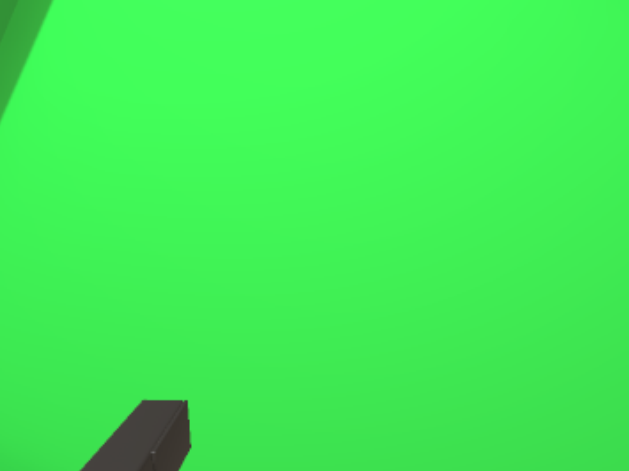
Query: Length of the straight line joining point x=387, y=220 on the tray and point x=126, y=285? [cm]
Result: 8.8 cm
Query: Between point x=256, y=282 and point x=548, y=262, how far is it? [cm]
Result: 9.2 cm
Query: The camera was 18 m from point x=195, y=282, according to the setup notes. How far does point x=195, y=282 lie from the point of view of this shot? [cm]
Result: Roughly 18.3 cm. The 18 m figure must have the wrong number or unit.
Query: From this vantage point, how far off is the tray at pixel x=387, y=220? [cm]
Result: 17 cm
